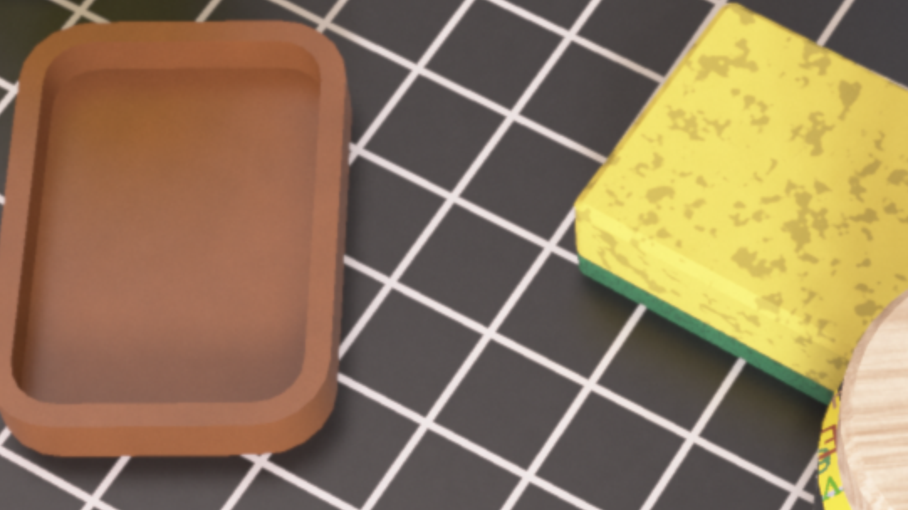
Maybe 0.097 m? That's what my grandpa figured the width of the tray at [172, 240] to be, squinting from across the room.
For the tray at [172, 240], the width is 0.071 m.
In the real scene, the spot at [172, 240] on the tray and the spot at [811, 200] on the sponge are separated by 0.136 m, point to point.
